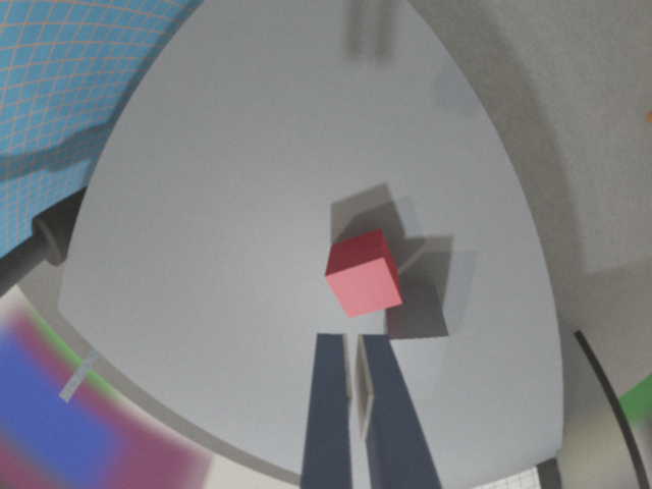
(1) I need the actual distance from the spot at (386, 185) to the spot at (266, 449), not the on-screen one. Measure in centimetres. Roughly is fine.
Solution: 69 centimetres
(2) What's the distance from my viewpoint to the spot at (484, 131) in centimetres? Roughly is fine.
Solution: 17 centimetres
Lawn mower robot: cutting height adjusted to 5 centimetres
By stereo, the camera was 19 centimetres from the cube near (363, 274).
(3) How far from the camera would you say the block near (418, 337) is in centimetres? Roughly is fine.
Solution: 19 centimetres
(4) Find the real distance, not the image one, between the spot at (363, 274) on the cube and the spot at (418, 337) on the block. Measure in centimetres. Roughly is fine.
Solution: 7 centimetres
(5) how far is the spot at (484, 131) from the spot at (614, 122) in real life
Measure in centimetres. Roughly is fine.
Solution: 139 centimetres
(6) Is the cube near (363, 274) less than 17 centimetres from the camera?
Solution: no
